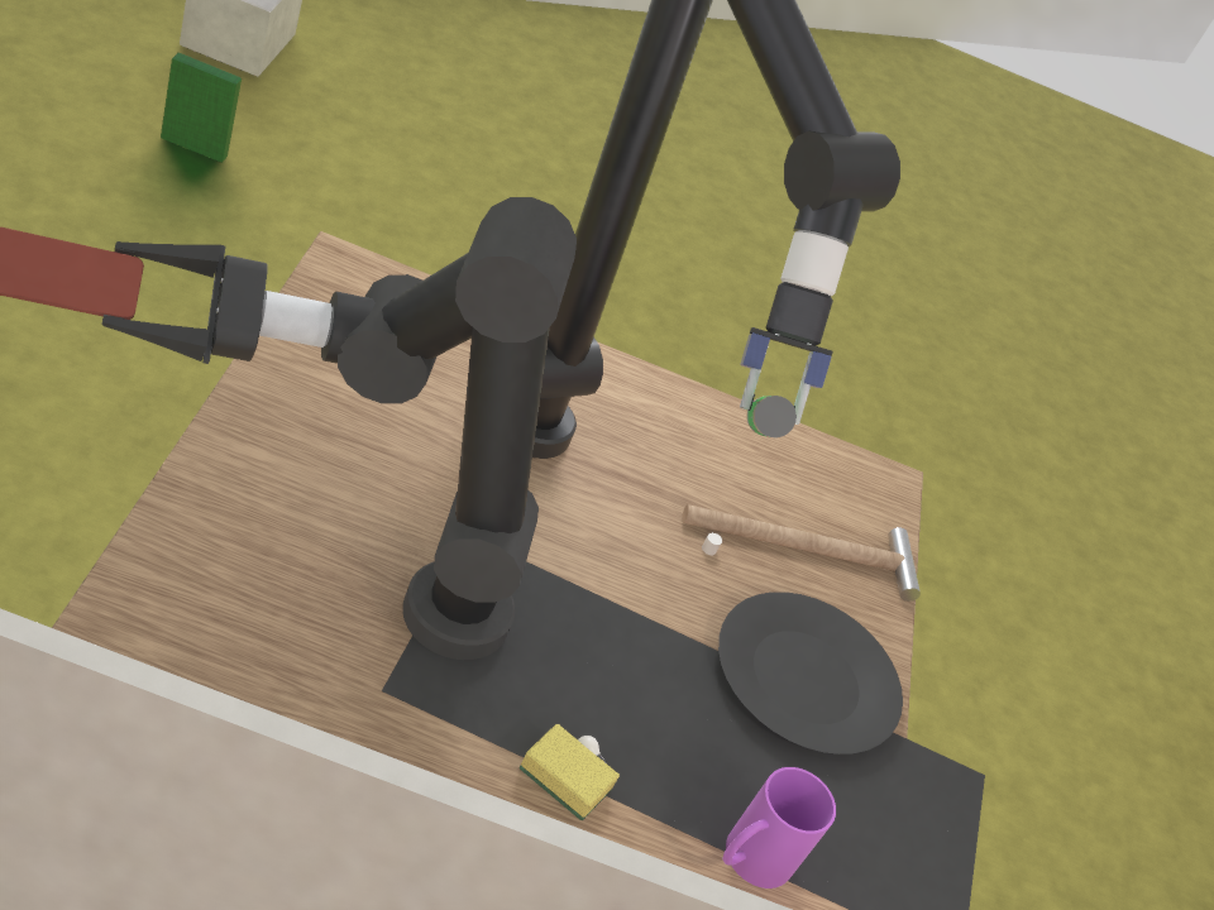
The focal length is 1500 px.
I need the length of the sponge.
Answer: around 0.09 meters
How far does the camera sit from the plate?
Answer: around 1.83 meters
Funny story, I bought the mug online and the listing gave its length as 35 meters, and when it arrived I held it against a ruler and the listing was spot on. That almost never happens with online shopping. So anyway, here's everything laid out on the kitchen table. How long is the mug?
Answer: 35 meters can't be right. It looks like about 0.13 meters.
